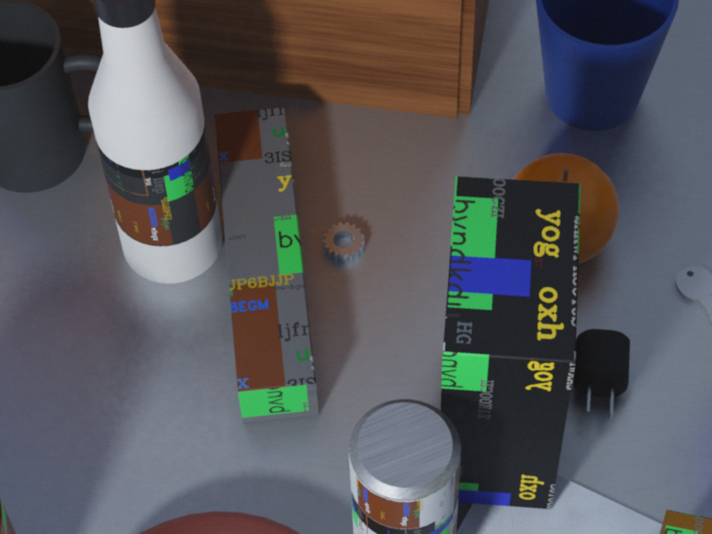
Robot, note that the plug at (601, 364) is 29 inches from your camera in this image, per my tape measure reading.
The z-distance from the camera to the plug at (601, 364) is 29 inches.
